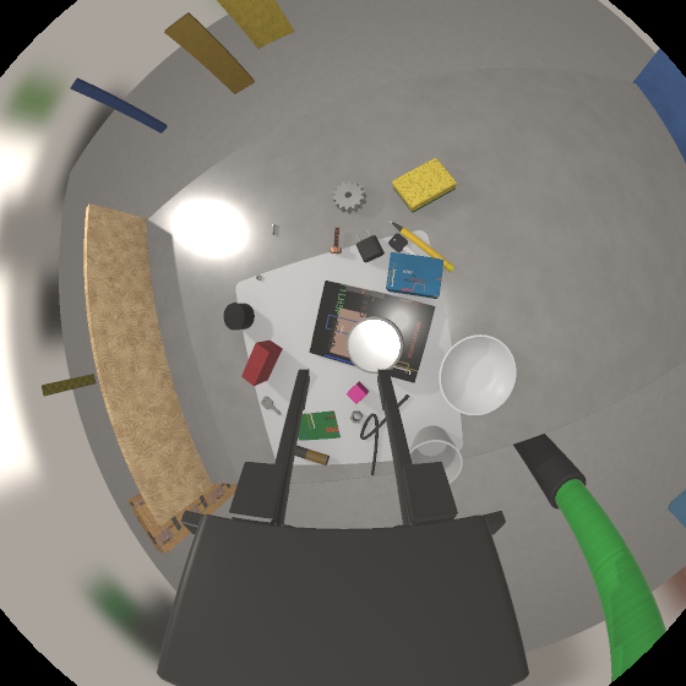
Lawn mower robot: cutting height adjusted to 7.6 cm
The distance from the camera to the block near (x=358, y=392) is 42.9 cm.
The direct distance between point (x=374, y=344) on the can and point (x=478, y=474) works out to 129.4 cm.
